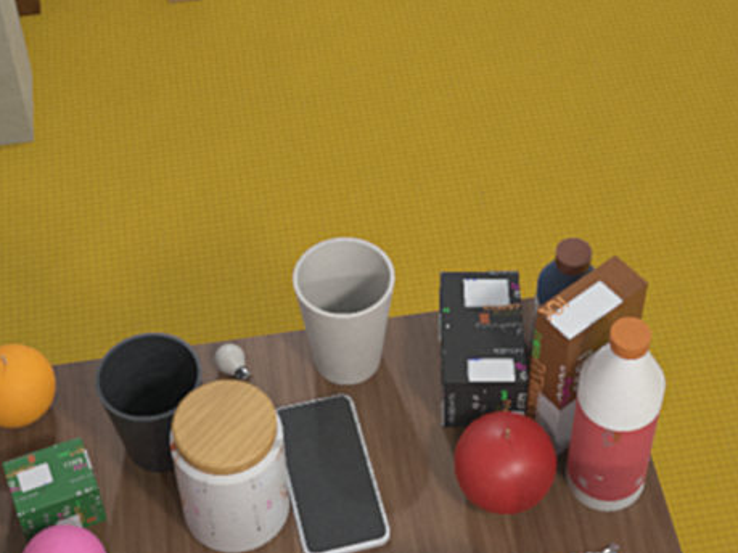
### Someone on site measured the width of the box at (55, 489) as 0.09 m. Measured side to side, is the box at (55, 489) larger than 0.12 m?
nope

